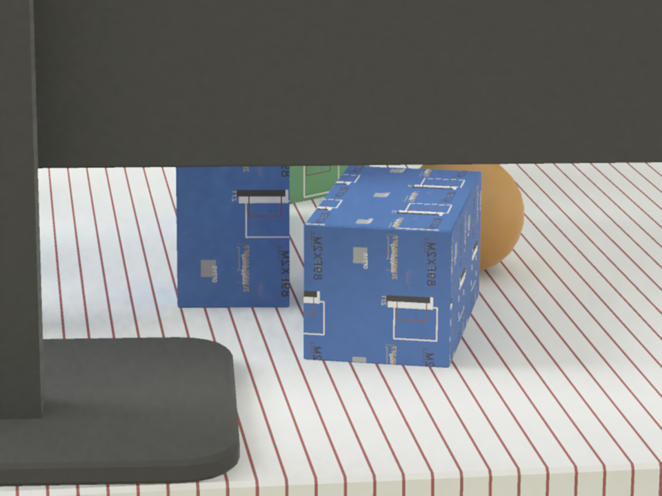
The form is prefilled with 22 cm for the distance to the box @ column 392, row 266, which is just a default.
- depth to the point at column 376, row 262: 106 cm
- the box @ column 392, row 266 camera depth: 106 cm
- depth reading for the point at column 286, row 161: 97 cm
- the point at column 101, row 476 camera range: 92 cm
